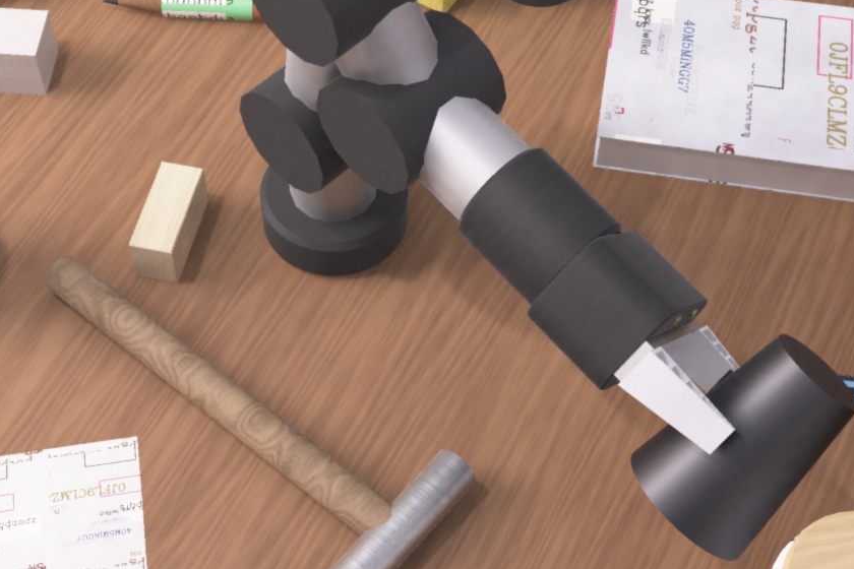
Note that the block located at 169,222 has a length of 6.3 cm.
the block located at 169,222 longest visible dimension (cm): 6.3
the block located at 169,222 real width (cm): 3.1
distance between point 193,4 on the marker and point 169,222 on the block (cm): 17.3
